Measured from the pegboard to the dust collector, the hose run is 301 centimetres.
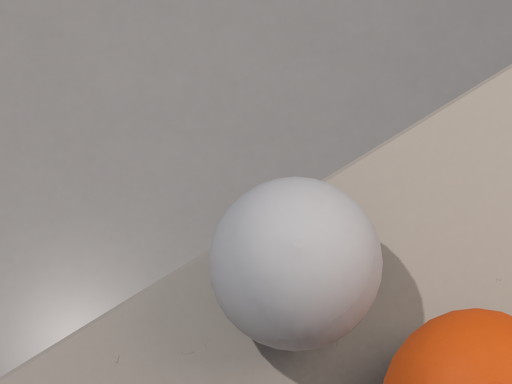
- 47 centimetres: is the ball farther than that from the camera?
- No
